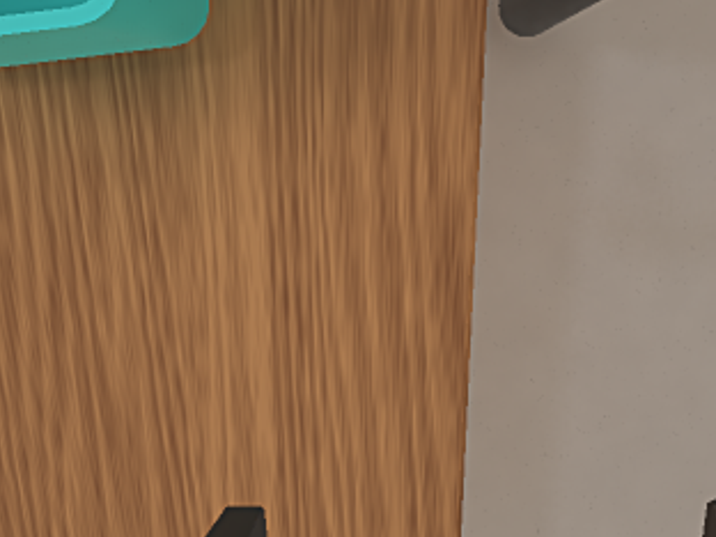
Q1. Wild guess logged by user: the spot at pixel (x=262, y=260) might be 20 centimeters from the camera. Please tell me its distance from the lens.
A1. 26 centimeters

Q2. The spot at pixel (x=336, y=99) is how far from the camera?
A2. 24 centimeters

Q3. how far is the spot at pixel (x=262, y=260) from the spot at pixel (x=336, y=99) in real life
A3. 8 centimeters

